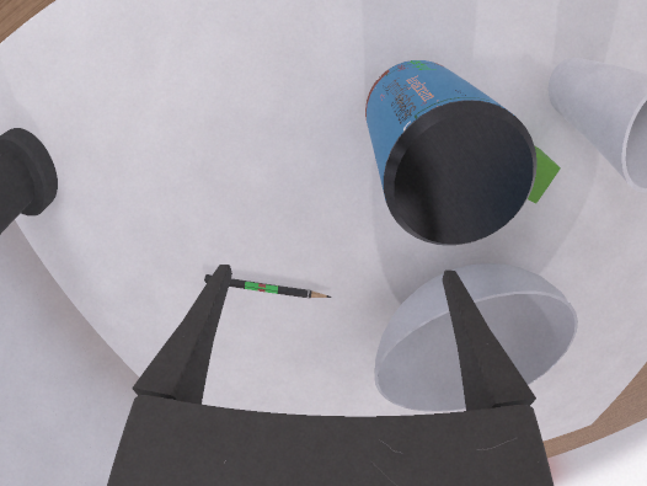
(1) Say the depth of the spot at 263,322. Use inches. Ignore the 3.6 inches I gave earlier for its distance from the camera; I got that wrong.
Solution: 14.8
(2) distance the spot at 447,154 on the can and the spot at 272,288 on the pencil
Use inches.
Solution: 9.3
